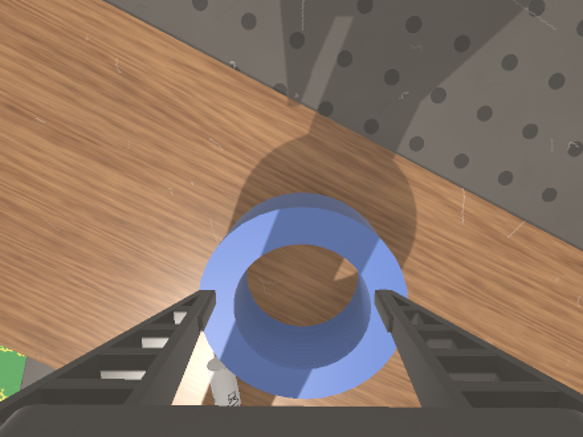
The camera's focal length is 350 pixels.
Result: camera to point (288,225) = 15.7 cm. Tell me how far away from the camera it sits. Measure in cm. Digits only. 15.7
